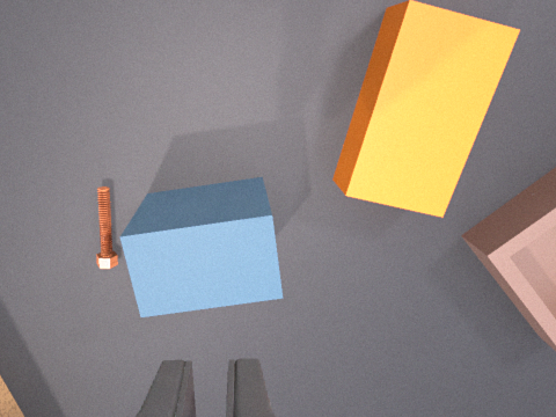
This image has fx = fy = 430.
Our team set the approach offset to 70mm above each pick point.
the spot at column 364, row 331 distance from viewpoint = 250mm.
